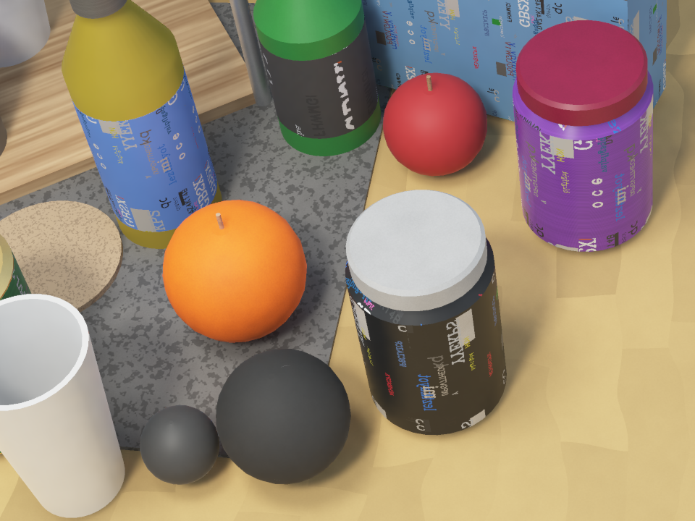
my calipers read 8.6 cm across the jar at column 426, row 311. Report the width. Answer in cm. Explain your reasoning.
True span ≈ 8.6 cm (as stated)
Answer: 8.6 cm
